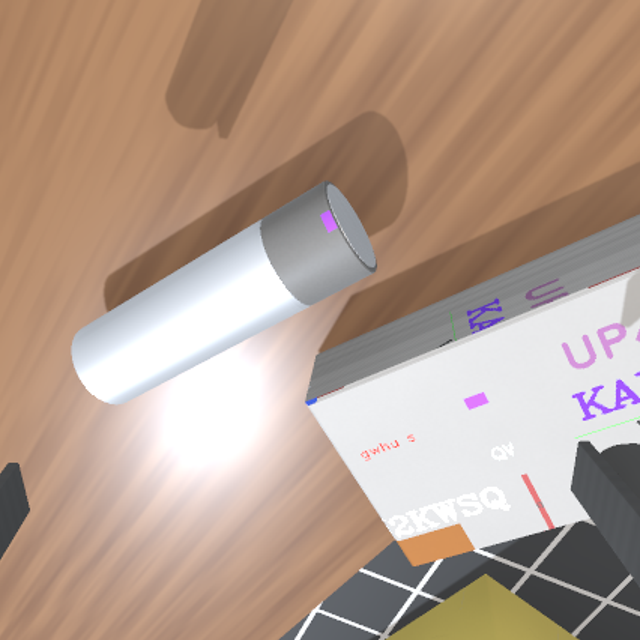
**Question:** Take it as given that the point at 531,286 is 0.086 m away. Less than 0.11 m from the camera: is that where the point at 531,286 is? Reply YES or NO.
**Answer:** YES

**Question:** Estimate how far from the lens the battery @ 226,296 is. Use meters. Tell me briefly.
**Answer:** That's 0.085 m.

